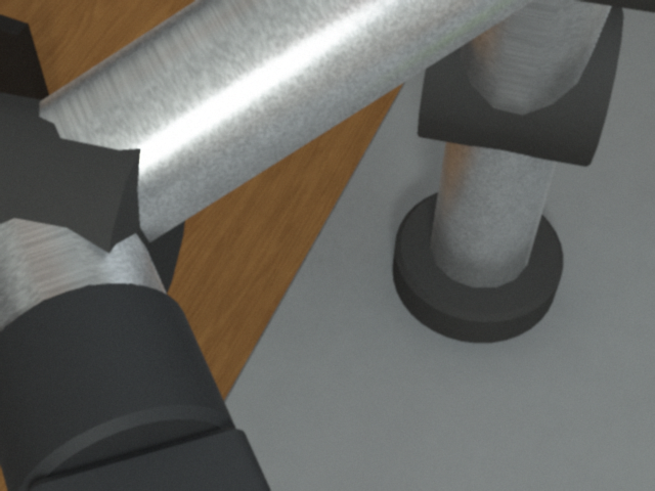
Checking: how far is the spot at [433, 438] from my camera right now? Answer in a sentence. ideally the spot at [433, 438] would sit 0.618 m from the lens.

That's 0.65 m.

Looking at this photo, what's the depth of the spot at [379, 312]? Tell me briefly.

0.708 m.

